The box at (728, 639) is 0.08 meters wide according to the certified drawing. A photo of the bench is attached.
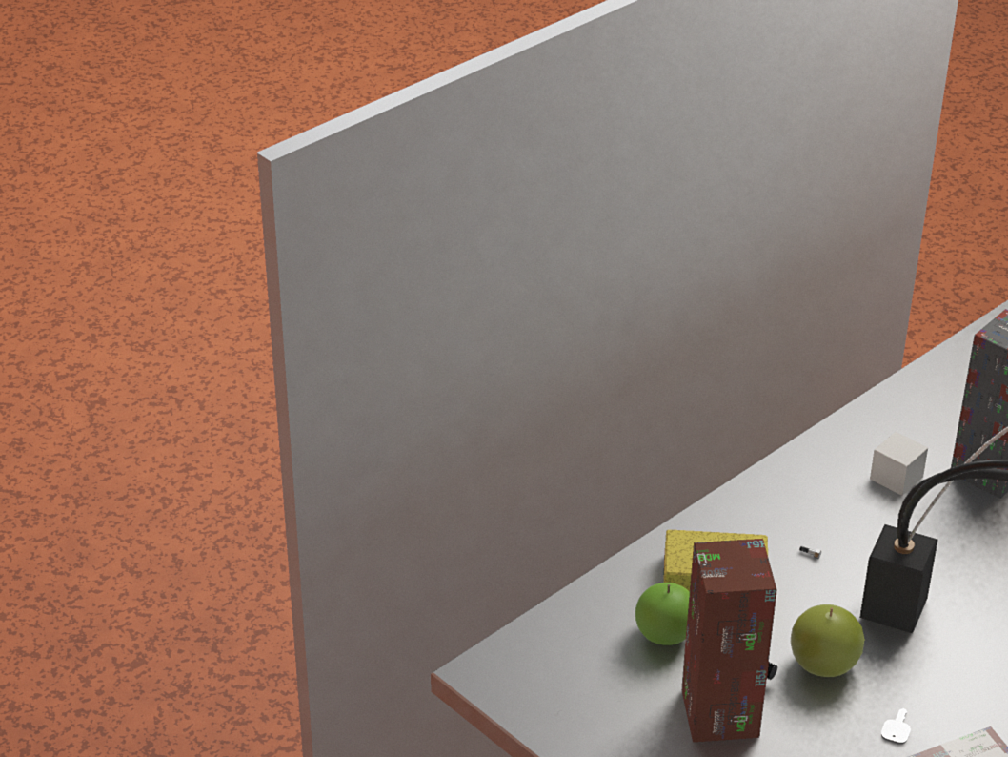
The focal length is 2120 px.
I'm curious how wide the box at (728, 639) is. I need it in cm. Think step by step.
True span ≈ 8.0 cm (given)
So the width is 8.0 cm.
